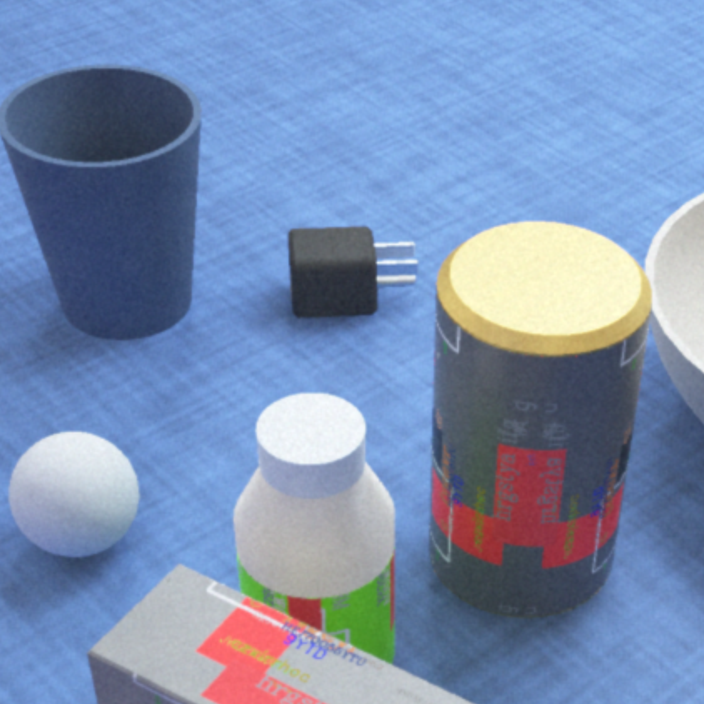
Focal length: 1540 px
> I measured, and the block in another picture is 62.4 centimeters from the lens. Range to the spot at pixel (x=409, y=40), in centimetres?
The depth of the spot at pixel (x=409, y=40) is 84.6 centimeters.
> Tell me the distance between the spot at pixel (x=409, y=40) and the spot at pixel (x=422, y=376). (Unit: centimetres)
The 3D distance between the spot at pixel (x=409, y=40) and the spot at pixel (x=422, y=376) comes to 28 centimeters.
